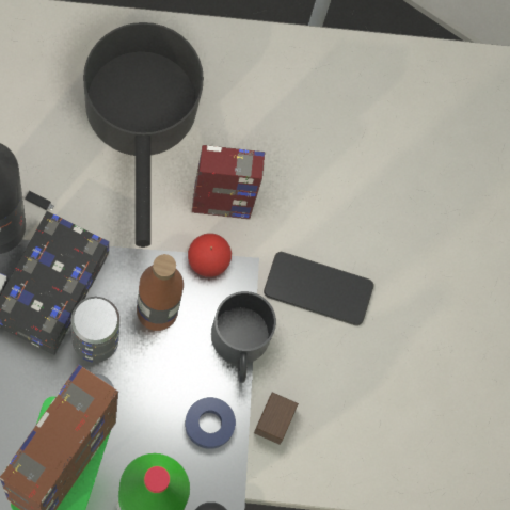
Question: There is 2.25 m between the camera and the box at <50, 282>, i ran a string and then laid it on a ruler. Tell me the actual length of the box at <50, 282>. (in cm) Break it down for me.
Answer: Depth ≈ 225.0 cm (from the question)
Opposite edges: (20, 337), (79, 227)
Span in pixels = sqrt((79 - 20)^2 + (337 - 227)^2) = 125 px
Focal length ≈ 1640 px
Actual span = depth * span in pixels / focal length = 225.0 * 125 / 1640 = 17.1 cm
